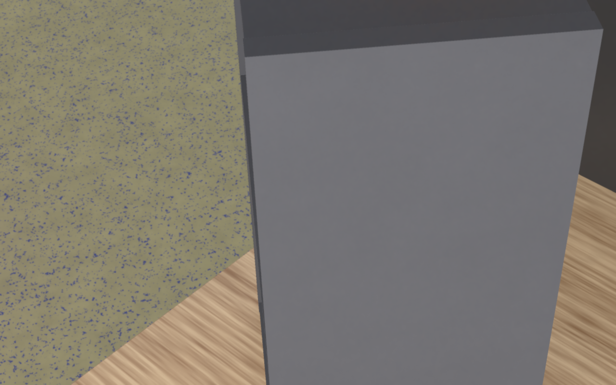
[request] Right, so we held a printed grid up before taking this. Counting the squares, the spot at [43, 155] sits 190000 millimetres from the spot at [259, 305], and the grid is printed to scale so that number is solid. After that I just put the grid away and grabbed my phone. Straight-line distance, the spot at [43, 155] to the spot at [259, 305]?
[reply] 190000 millimetres can't be right. It looks like about 1720 millimetres.
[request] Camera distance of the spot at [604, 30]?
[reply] I'd say 1120 millimetres.
